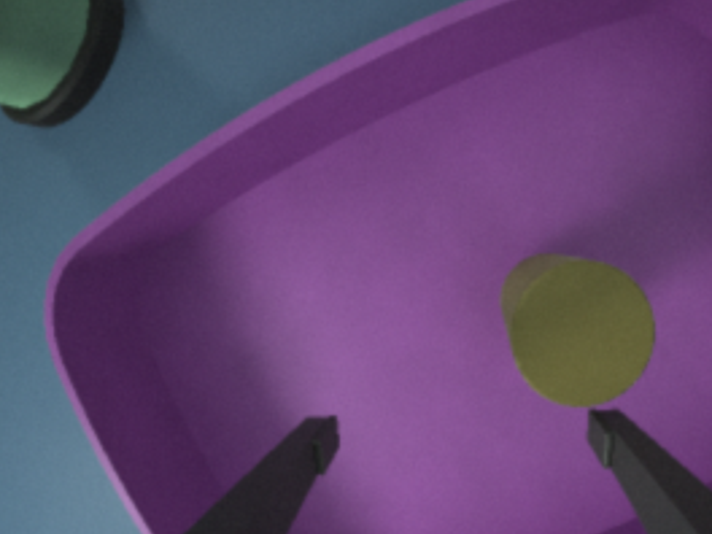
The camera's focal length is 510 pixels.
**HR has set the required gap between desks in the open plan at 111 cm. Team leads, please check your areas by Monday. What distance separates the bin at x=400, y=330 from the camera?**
20 cm

